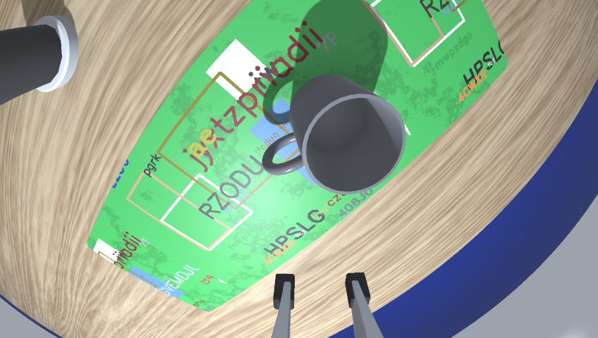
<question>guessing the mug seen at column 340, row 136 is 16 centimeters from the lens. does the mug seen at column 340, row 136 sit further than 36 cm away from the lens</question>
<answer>no</answer>
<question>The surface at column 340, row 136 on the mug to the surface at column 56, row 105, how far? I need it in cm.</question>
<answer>36.1 cm</answer>
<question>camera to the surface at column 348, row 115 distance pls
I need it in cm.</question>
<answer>27.1 cm</answer>
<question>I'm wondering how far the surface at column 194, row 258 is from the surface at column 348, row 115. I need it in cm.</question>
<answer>30.1 cm</answer>
